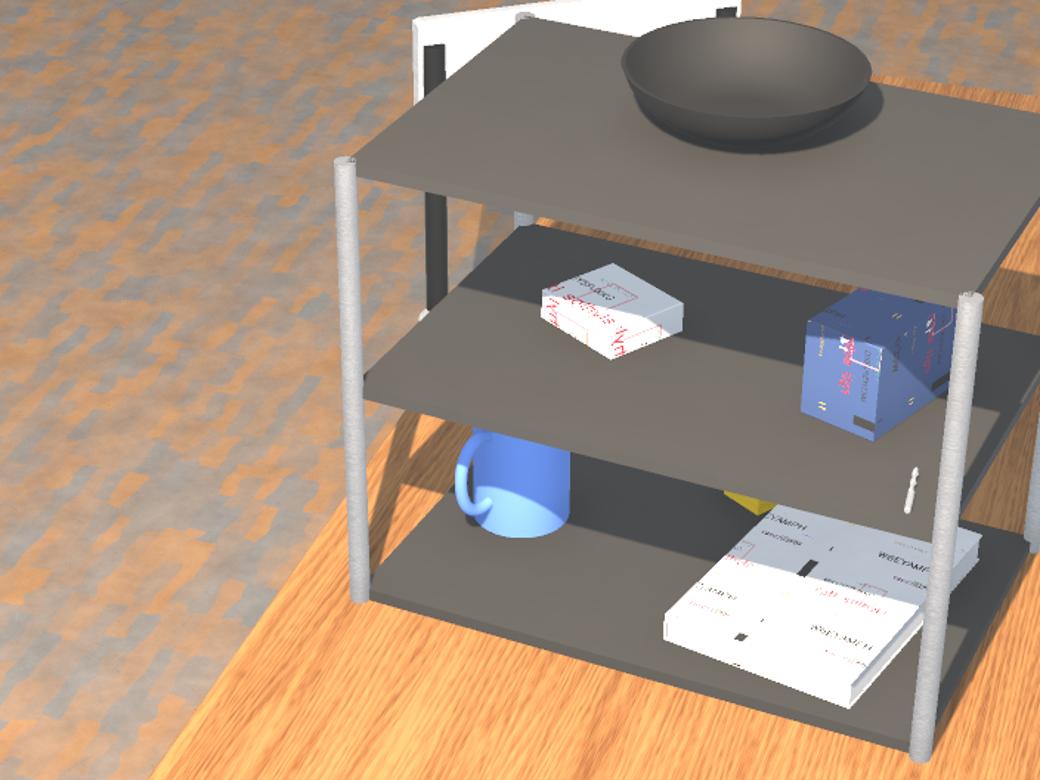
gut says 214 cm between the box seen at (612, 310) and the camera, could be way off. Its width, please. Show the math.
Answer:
Distance ≈ 200.2 cm
Endpoints: (562, 283), (661, 339)
Size in the image = √((661 − 562)² + (339 − 283)²) = 114 px
Focal length ≈ 2560 px
True size = distance × size in the image ÷ focal length = 200.2 × 114 ÷ 2560 = 8.9 cm
